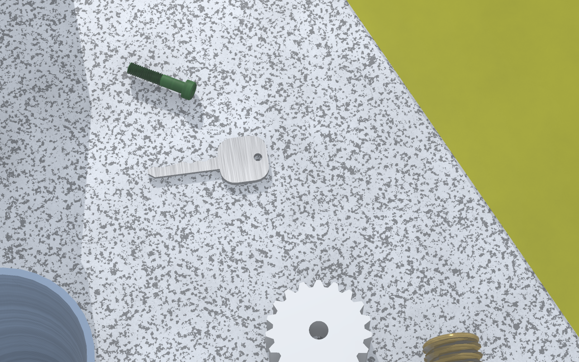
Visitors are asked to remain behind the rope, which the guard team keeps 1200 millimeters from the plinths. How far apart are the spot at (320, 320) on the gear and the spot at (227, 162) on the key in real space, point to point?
Just about 97 millimeters.

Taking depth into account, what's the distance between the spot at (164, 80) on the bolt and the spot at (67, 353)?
It comes to 153 millimeters.

